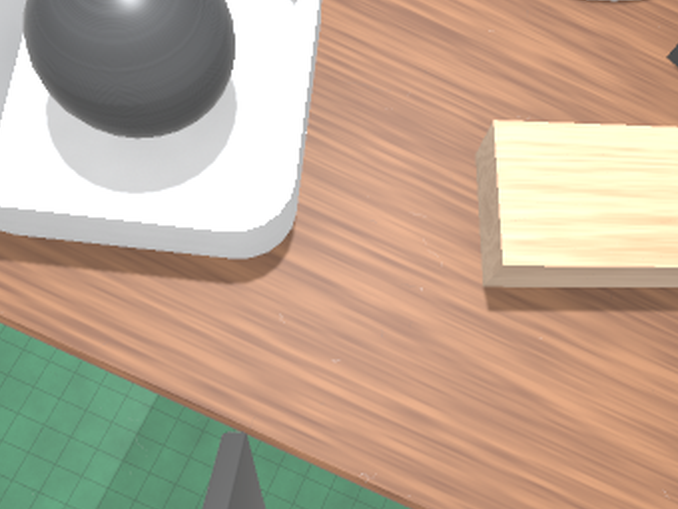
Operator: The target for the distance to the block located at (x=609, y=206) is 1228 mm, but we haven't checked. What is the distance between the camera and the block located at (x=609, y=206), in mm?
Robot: around 256 mm
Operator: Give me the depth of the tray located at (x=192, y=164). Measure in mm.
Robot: around 283 mm
